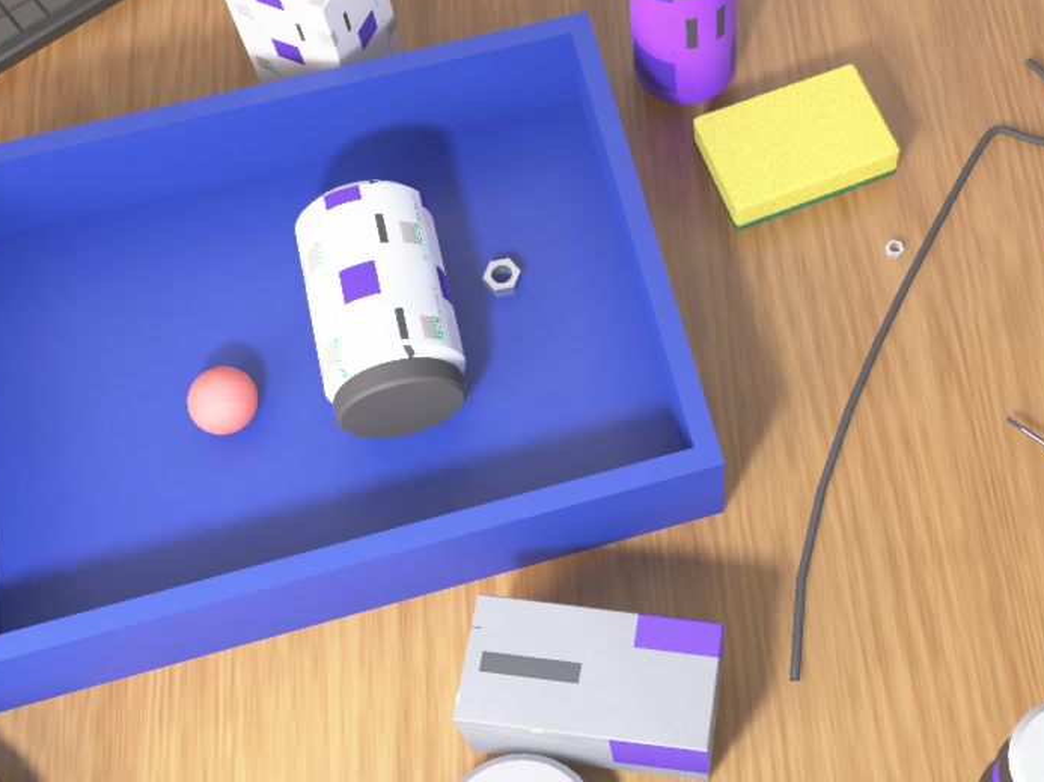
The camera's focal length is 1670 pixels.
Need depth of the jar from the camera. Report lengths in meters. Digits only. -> 0.897
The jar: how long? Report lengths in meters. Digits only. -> 0.144
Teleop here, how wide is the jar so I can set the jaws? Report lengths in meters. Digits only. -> 0.074
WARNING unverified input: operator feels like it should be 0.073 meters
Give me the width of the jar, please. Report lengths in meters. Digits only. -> 0.074
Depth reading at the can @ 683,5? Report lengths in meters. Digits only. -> 0.964
